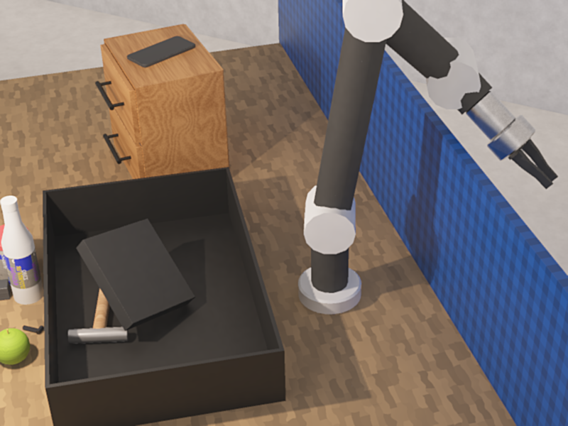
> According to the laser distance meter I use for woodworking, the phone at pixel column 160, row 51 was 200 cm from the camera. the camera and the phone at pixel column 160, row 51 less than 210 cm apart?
yes
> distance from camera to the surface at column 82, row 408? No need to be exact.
148 cm
